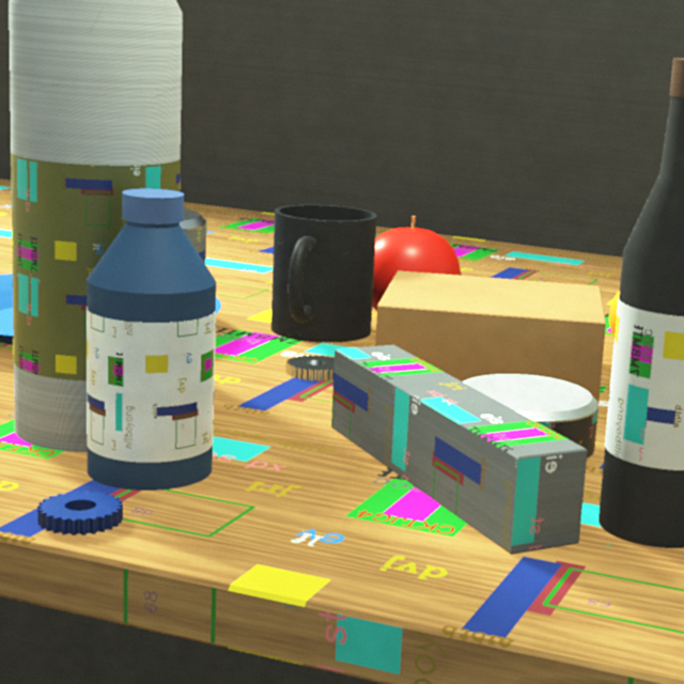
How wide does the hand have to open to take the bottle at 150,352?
approx. 6.2 centimeters
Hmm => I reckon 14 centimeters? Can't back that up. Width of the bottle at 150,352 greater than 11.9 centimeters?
no
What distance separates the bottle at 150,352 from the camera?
approx. 68.7 centimeters
